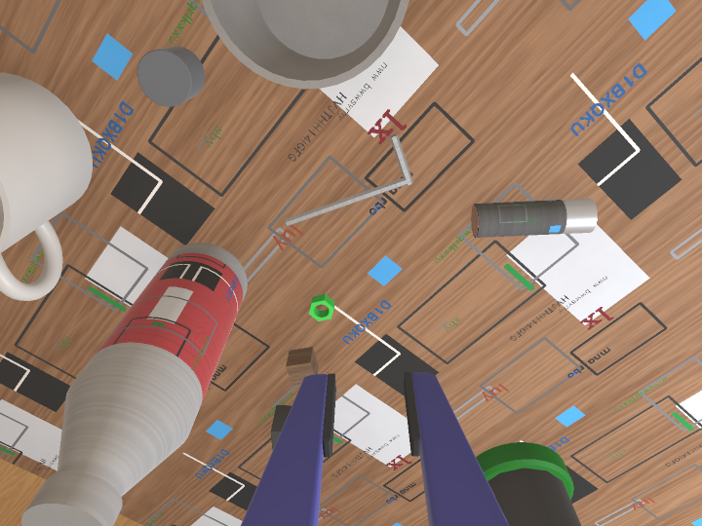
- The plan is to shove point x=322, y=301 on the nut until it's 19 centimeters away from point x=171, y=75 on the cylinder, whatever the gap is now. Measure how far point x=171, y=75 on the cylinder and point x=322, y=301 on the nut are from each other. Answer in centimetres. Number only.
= 16.5
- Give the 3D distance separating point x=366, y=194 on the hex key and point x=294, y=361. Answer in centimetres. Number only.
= 13.5
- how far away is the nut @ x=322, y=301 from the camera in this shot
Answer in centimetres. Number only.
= 32.5
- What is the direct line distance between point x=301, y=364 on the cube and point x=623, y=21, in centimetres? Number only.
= 28.3
